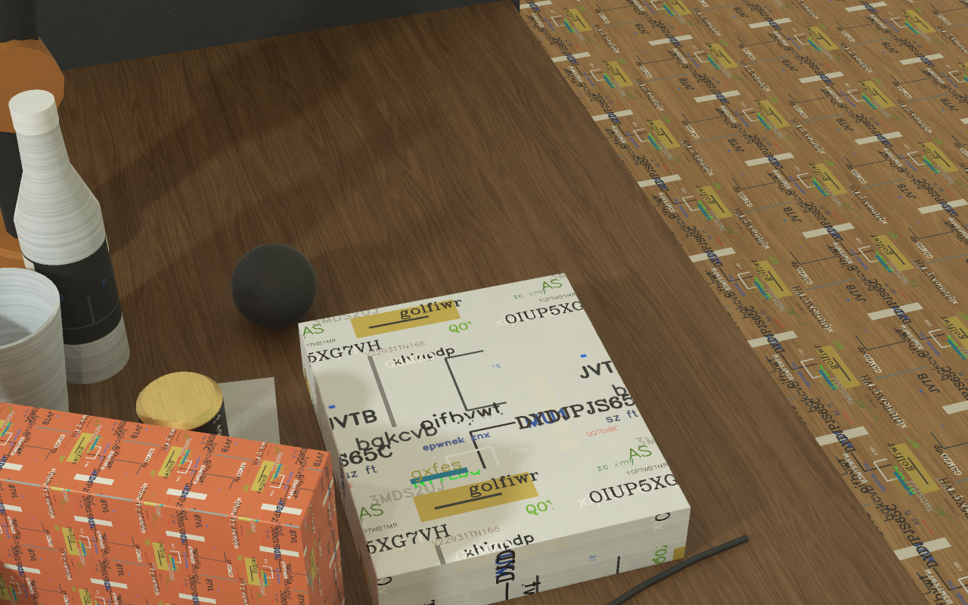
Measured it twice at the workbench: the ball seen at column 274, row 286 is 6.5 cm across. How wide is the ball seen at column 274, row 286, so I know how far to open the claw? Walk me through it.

Physical size = 6.5 cm (as stated)
There's nothing to calculate: the width is 6.5 cm.
